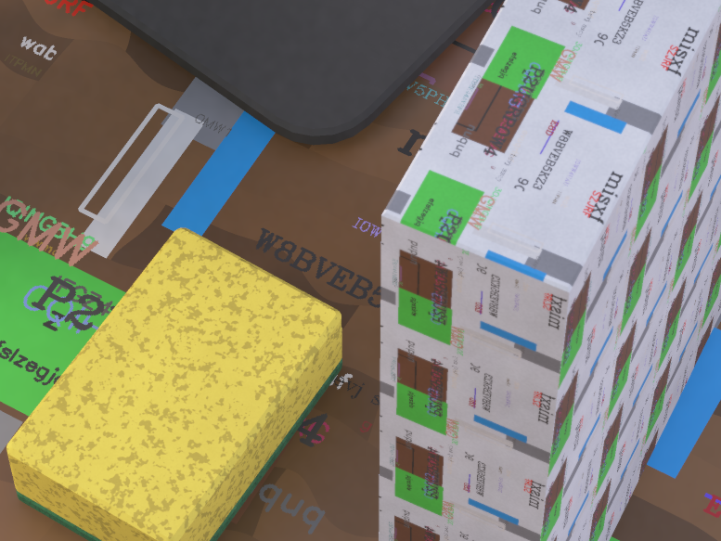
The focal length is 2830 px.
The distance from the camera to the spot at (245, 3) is 1.107 m.
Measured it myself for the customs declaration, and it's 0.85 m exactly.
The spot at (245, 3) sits 0.85 m from the camera.
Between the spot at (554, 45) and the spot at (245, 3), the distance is 0.283 m.
